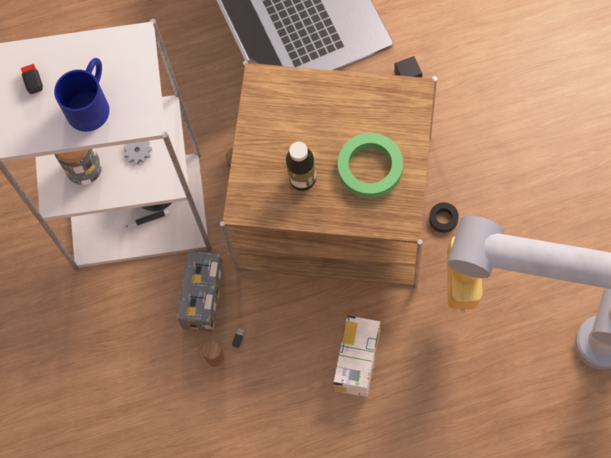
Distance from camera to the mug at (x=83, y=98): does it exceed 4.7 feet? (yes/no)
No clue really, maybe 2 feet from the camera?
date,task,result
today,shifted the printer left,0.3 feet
yes
